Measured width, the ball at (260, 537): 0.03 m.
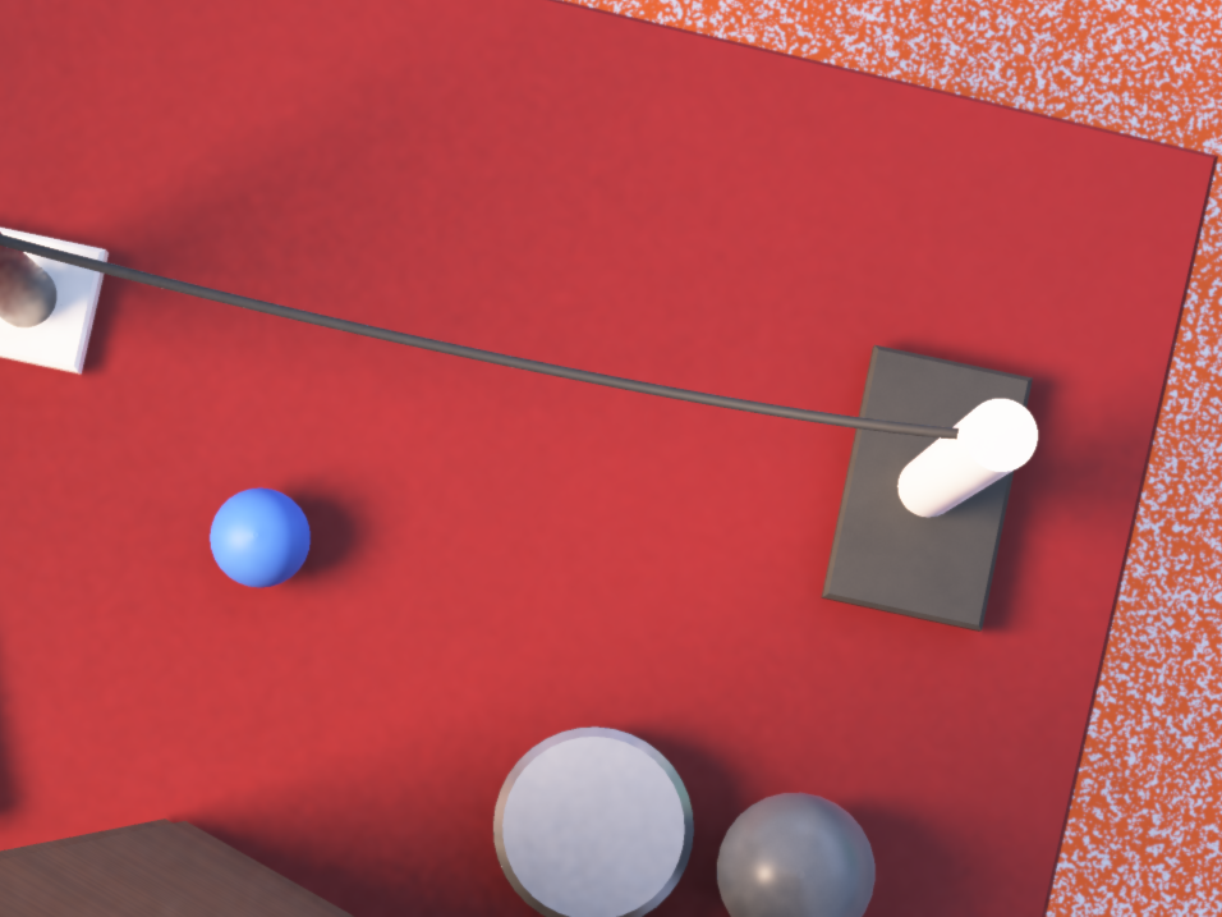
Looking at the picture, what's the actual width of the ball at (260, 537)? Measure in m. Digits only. 0.03
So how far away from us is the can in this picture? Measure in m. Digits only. 1.06
